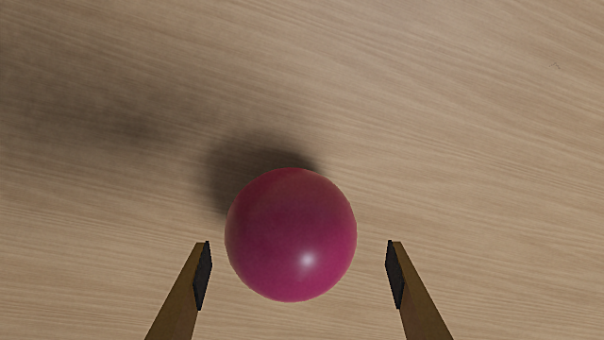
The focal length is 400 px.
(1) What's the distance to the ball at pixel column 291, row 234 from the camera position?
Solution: 17 cm
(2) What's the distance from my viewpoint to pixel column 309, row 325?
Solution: 30 cm
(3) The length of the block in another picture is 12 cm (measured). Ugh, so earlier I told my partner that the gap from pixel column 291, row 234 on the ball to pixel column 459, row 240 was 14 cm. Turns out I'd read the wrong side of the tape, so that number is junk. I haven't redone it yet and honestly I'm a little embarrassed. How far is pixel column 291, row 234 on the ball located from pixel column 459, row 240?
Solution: 15 cm
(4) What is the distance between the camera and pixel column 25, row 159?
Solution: 20 cm
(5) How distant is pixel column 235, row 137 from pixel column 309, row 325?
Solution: 16 cm
